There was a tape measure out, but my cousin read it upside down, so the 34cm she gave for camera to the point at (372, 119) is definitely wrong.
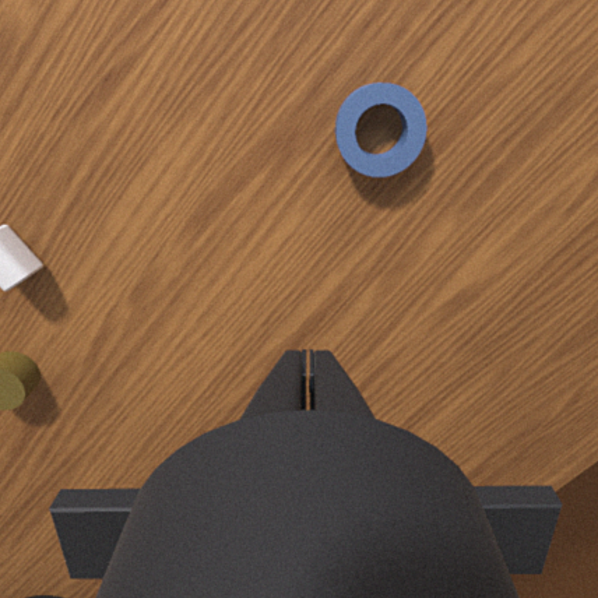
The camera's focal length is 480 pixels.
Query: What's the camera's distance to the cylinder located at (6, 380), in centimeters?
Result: 36
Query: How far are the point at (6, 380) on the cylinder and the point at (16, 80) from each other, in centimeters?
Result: 21
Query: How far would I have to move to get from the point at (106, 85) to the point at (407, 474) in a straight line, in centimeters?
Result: 30
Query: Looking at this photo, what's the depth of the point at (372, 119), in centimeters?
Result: 30
